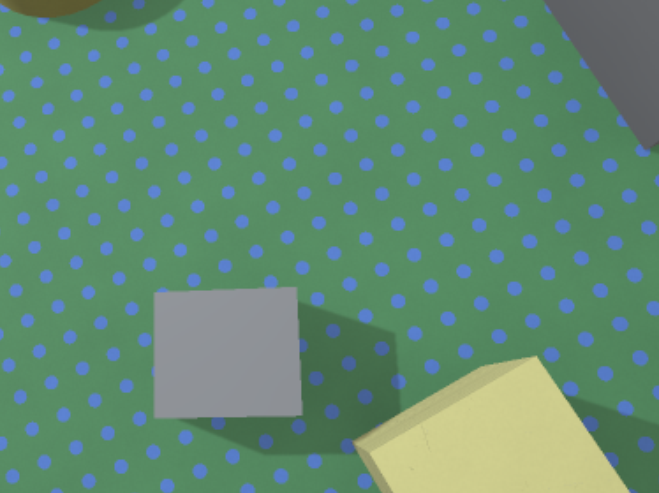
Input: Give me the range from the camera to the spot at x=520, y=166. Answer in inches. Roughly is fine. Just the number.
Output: 8
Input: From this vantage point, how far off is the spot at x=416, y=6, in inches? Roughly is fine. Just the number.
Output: 8
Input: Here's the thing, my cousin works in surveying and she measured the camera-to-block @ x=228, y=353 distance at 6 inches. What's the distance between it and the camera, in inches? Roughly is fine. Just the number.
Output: 6
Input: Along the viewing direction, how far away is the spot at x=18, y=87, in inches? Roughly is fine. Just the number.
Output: 7
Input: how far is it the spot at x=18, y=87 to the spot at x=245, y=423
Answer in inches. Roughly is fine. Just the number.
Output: 5
